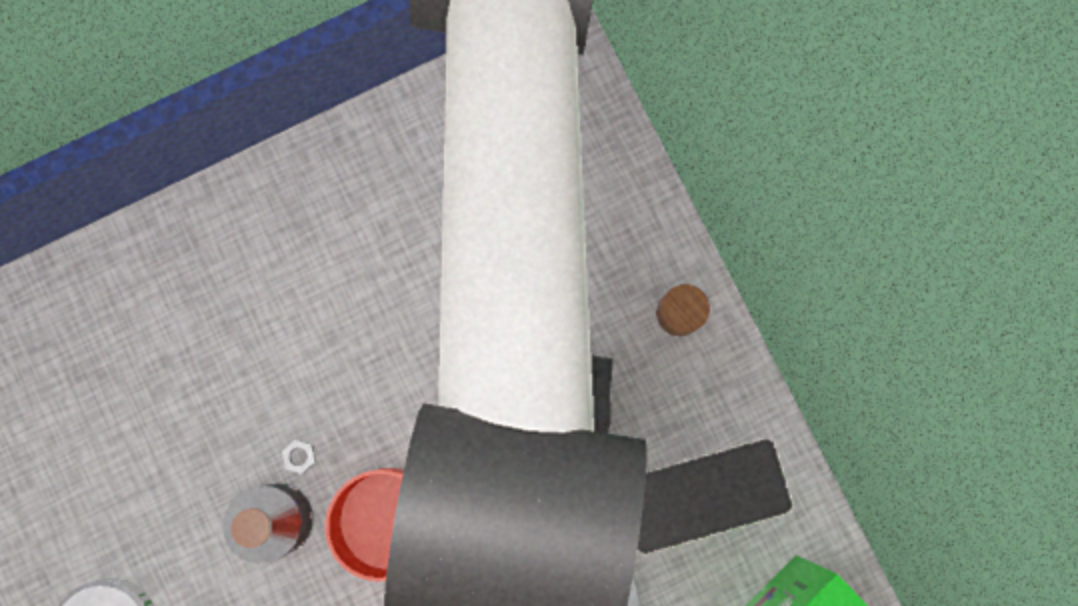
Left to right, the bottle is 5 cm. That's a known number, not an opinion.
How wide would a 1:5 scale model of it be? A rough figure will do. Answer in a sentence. That comes to 1 cm.
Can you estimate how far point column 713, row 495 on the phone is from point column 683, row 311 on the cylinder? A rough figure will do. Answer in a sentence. From point column 683, row 311 on the cylinder to point column 713, row 495 on the phone it is 15 cm.
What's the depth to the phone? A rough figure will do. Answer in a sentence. Measured from the camera, the phone is 114 cm away.
